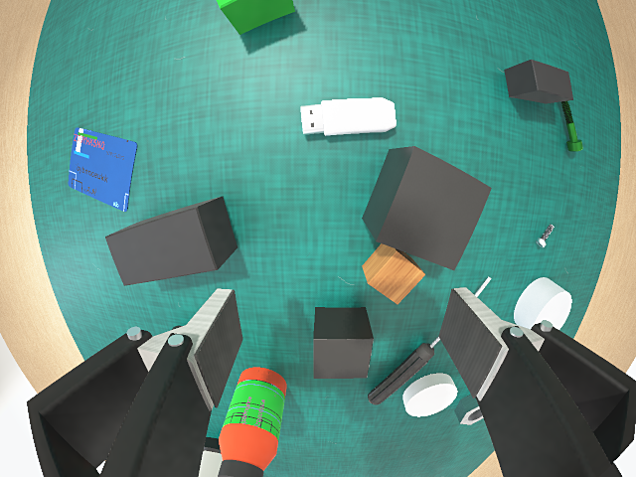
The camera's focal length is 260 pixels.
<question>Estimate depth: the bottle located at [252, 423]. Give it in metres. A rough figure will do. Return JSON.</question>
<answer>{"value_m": 0.14}</answer>
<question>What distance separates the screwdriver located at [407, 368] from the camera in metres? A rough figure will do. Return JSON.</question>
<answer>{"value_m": 0.18}</answer>
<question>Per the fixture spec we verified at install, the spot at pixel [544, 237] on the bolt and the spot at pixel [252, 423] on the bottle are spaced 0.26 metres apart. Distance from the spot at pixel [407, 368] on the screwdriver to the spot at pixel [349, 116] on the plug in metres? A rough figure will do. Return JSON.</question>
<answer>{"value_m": 0.18}</answer>
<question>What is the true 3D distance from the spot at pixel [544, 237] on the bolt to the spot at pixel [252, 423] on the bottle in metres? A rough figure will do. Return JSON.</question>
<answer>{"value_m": 0.26}</answer>
